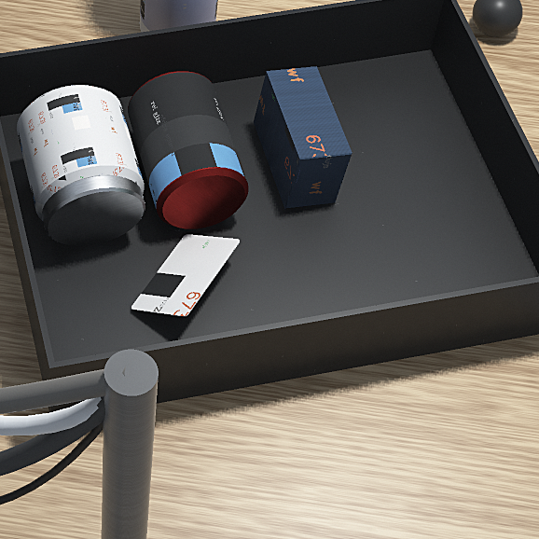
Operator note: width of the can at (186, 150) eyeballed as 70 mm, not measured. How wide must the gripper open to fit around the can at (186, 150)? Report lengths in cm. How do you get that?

Depth ≈ 117.8 cm
Edges: (142, 165), (230, 134)
Size in pixels = √((230 - 142)² + (165 - 134)²) = 93 px
Focal length ≈ 1510 px
Physical size = depth × size in pixels / focal length = 117.8 × 93 / 1510 = 7.3 cm
